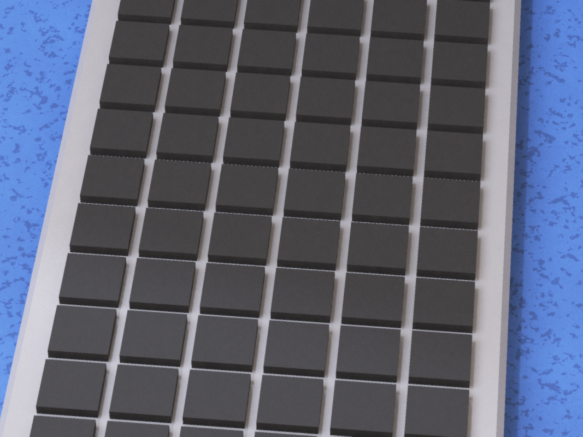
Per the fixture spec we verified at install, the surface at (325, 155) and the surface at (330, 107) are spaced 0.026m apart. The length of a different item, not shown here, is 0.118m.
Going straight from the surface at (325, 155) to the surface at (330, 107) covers 0.026m.
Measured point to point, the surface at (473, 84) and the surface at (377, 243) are 0.094m apart.
